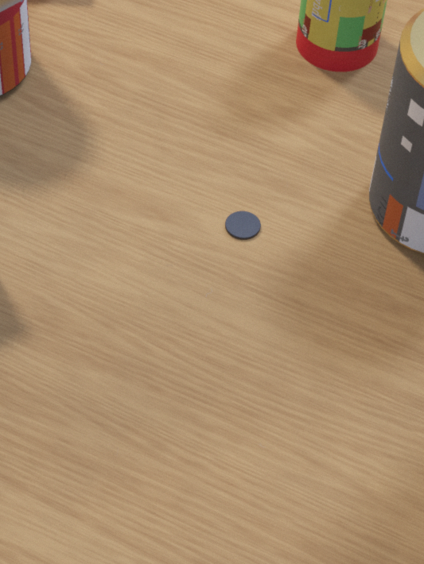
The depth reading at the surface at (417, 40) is 63 cm.
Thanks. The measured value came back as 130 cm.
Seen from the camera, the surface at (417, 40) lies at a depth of 130 cm.
